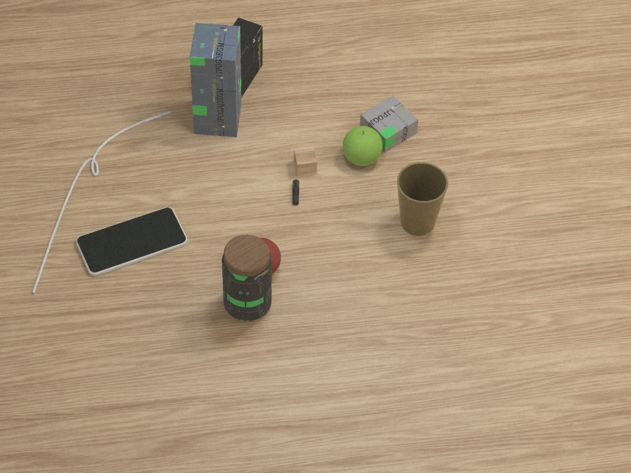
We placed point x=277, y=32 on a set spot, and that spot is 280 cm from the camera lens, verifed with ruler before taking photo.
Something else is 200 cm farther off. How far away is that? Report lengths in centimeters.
Going by the figure you gave, it's 480 cm.

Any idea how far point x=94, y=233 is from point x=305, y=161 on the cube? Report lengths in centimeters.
It comes to 34 cm.

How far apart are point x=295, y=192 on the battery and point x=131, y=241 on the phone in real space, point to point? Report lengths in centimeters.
It comes to 27 cm.

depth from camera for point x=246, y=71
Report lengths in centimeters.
Depth: 269 cm.

